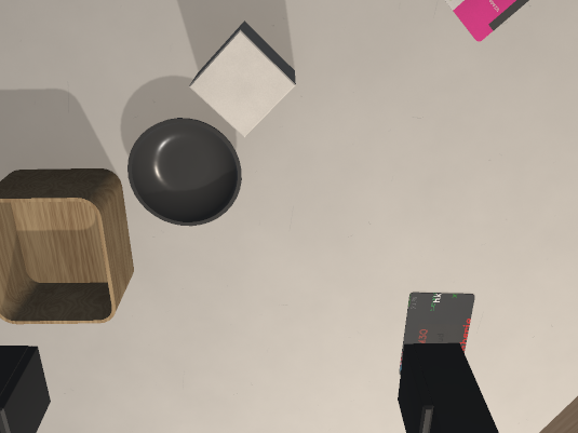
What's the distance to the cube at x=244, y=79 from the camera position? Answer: Looks like 0.374 meters.
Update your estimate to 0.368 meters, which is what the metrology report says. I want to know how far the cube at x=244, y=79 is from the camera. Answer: The depth is 0.368 meters.
